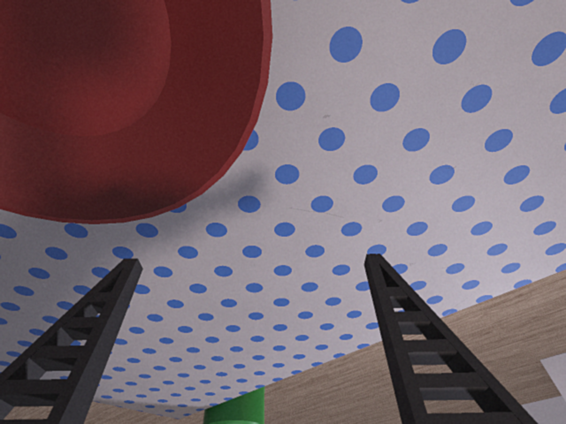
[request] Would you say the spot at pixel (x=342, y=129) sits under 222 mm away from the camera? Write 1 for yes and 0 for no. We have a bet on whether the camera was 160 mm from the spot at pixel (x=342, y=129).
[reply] 1
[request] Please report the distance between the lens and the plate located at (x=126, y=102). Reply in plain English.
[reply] The plate located at (x=126, y=102) has a depth from the camera of 137 mm.
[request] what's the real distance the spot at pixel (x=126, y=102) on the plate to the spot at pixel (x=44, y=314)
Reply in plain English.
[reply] A string stretched from the spot at pixel (x=126, y=102) on the plate to the spot at pixel (x=44, y=314) would measure 221 mm.
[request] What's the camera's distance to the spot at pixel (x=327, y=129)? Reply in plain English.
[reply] The distance from the camera to the spot at pixel (x=327, y=129) is 153 mm.
